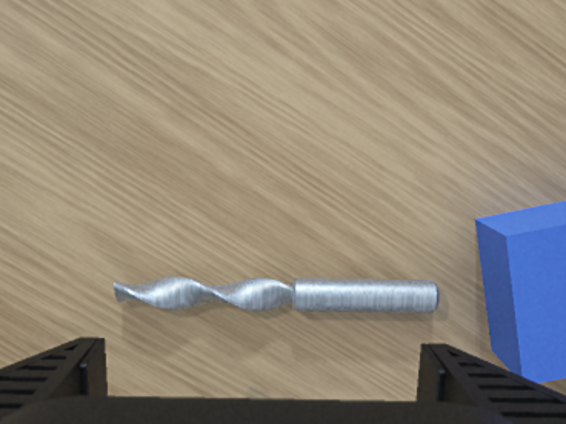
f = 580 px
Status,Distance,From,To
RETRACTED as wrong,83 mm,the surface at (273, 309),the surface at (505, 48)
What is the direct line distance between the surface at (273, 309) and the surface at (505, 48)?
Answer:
About 106 mm.
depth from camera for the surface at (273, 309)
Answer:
About 189 mm.
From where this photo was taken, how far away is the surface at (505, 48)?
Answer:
About 176 mm.
